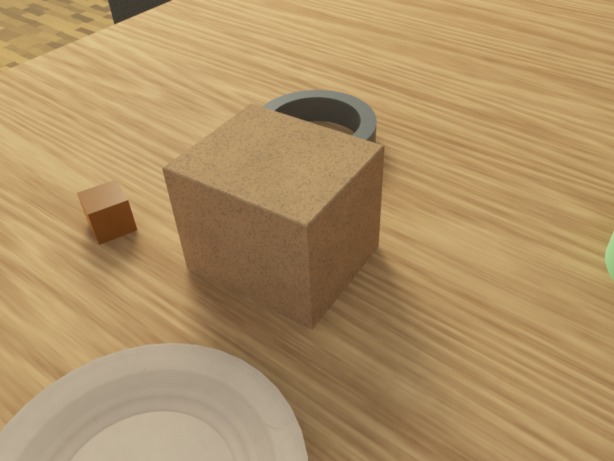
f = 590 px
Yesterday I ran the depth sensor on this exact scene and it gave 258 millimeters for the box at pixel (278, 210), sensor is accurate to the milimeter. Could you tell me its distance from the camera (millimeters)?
258 millimeters
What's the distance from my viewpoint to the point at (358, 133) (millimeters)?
392 millimeters
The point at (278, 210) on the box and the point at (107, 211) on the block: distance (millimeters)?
132 millimeters
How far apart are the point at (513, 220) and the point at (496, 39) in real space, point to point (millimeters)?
258 millimeters
